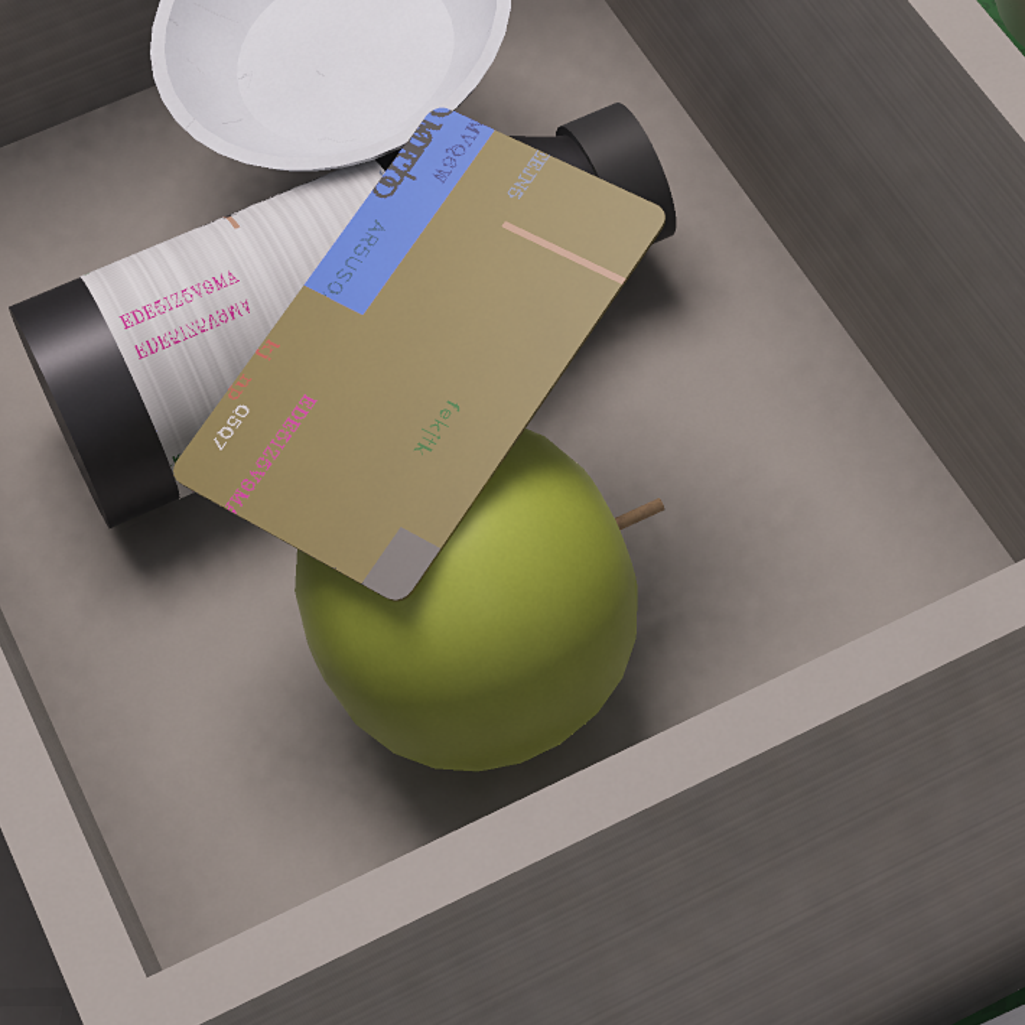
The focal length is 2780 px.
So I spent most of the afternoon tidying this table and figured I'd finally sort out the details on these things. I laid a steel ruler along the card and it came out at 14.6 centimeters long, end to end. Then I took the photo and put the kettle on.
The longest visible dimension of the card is 14.6 centimeters.
